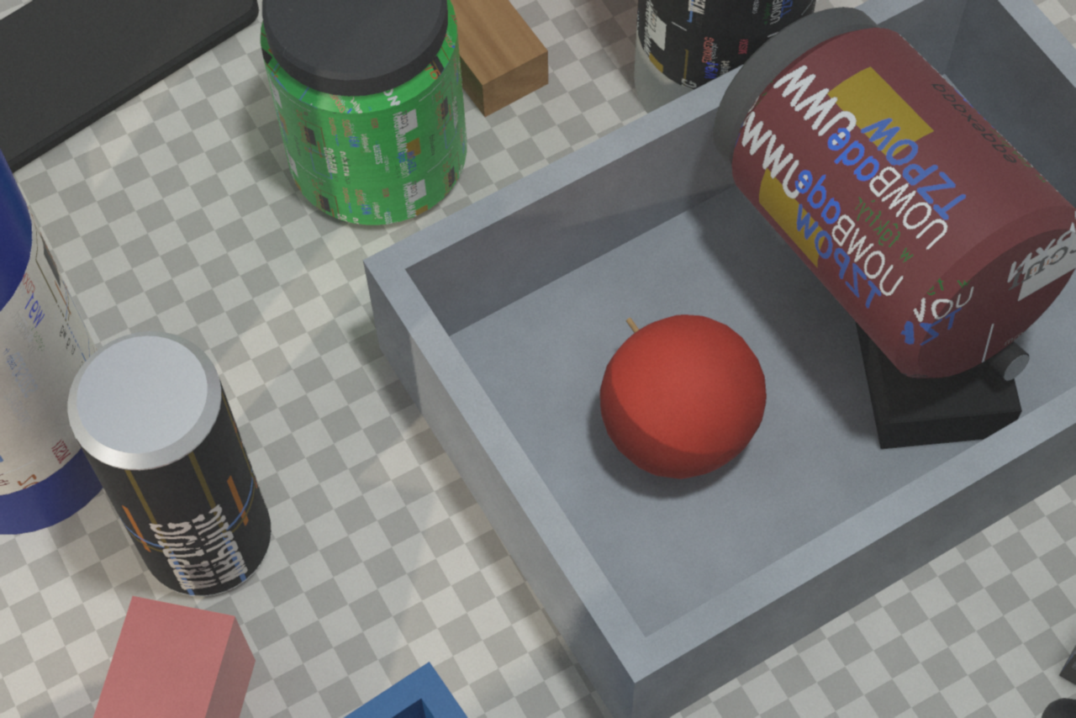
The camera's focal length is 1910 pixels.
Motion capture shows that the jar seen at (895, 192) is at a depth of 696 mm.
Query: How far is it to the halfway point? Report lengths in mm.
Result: 348 mm
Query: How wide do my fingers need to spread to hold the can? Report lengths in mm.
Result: 51 mm
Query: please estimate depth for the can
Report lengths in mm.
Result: 649 mm
